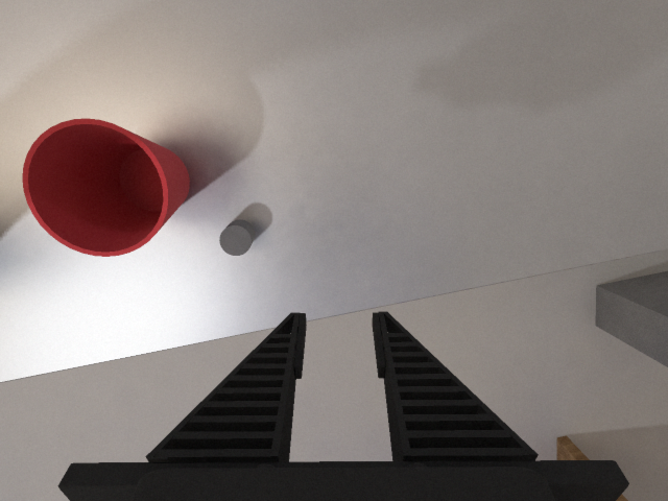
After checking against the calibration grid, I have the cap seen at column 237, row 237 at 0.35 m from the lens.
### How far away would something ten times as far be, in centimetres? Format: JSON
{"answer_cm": 350}

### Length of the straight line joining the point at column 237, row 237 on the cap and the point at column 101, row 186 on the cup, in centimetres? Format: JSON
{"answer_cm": 12.4}

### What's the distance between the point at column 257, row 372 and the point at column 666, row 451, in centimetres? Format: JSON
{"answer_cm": 205.4}

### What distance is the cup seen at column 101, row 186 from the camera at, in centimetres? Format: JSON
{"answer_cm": 32.7}

